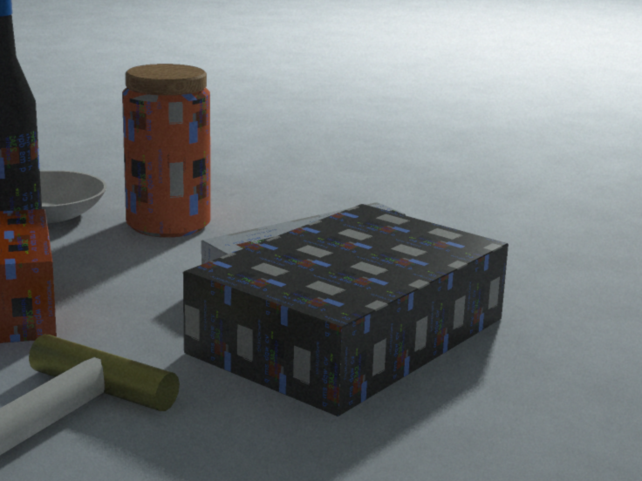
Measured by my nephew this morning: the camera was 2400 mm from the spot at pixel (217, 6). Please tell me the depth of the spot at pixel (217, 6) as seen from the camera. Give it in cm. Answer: 240 centimeters.
